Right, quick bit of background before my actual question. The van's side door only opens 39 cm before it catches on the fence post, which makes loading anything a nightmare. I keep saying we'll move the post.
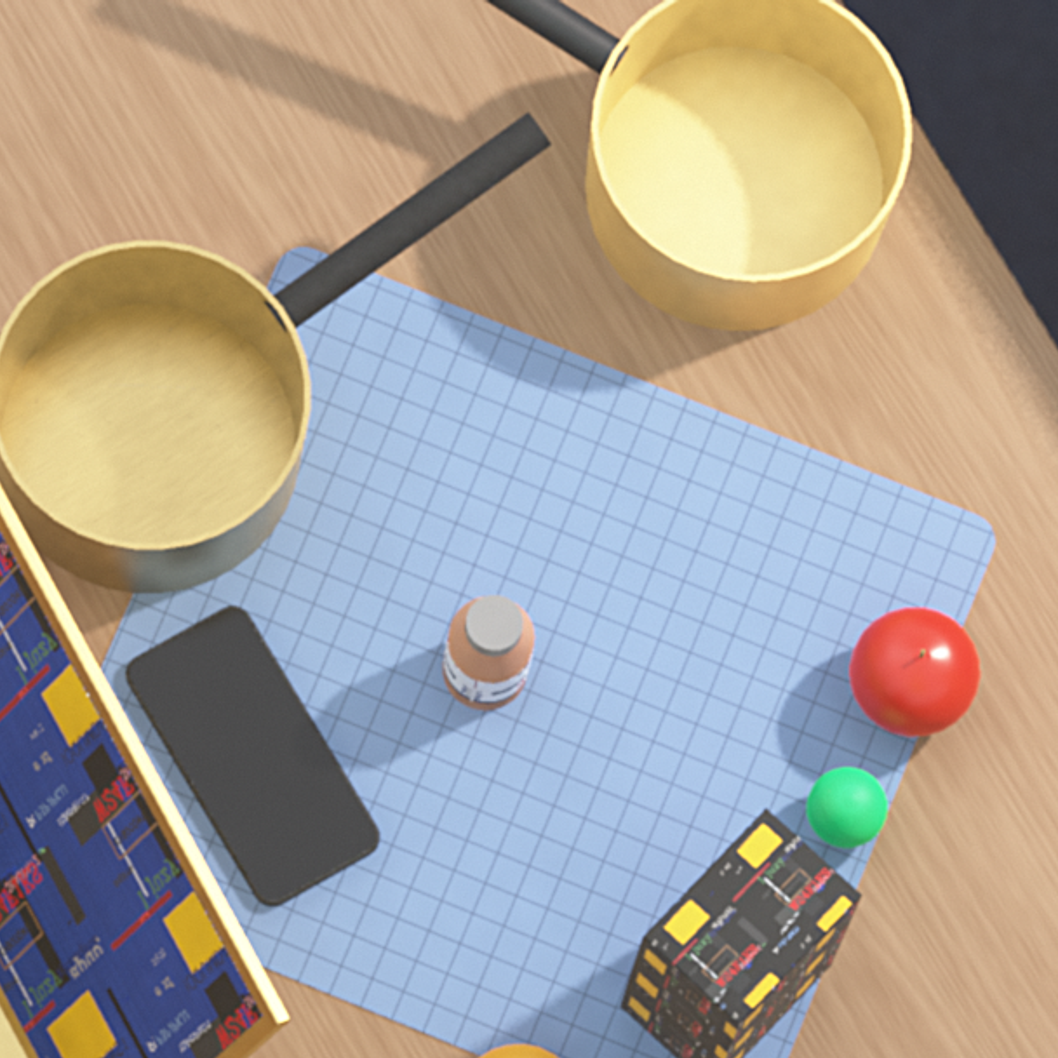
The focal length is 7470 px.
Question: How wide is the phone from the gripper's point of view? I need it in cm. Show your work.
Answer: Depth ≈ 396.8 cm
Opposite edges: (193, 791), (311, 720)
Size in pixels = √((311 − 193)² + (791 − 720)²) = 138 px
Actual size = depth × size in pixels / focal length = 396.8 × 138 / 7470 = 7.3 cm
